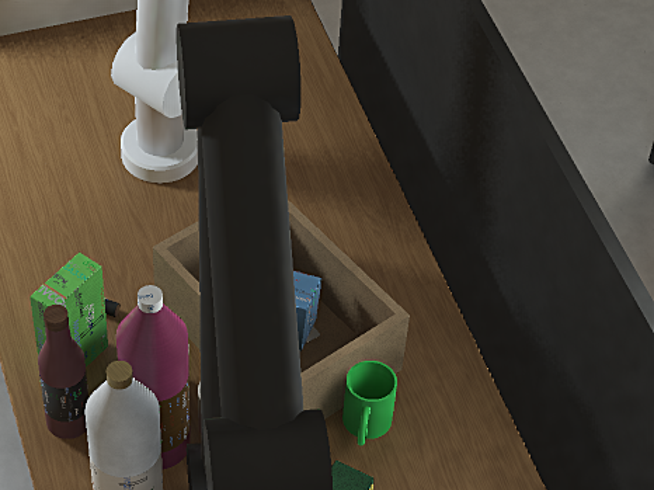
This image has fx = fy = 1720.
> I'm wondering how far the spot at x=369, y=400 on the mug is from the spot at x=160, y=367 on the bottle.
0.3 meters.
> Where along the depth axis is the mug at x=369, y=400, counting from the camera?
2.2 meters.
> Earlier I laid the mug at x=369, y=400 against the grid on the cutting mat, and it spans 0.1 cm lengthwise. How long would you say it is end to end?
Roughly 0.1 meters. The 0.1 cm figure must have the wrong number or unit.
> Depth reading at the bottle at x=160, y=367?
2.1 meters.
